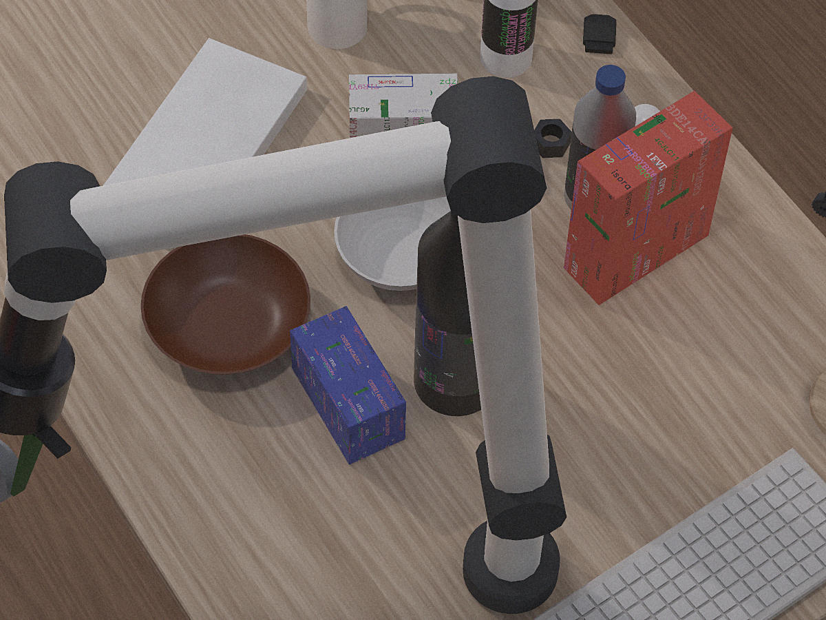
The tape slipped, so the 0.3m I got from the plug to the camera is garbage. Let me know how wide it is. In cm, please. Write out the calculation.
Distance ≈ 248.0 cm
Opposite edges: (583, 33), (615, 34)
Span in pixels = √((615 − 583)² + (34 − 33)²) = 32 px
Focal length ≈ 2160 px
Physical span = distance × span in pixels ÷ focal length = 248.0 × 32 ÷ 2160 = 3.7 cm
